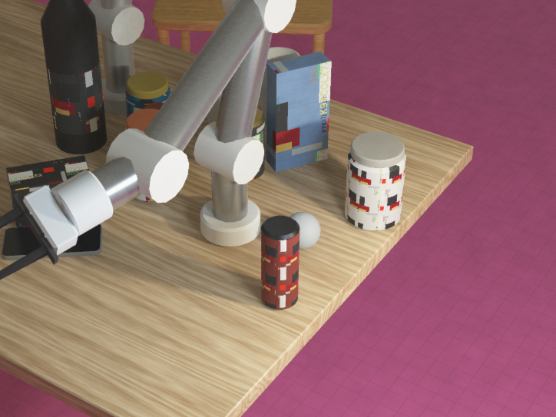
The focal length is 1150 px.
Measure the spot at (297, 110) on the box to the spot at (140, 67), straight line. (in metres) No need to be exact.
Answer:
0.5
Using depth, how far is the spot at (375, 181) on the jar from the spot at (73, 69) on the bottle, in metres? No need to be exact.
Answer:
0.5
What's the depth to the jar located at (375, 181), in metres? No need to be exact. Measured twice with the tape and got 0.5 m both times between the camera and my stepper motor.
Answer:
1.7
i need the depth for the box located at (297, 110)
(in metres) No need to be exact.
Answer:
1.8
